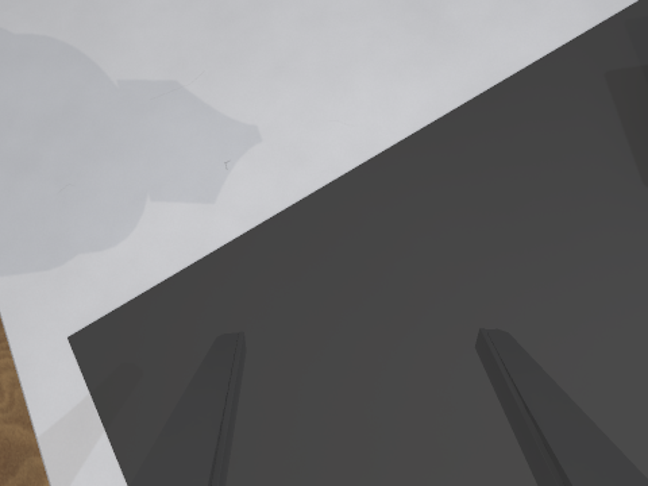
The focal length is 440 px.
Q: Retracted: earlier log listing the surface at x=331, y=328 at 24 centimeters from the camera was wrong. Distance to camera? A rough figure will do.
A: 18 centimeters
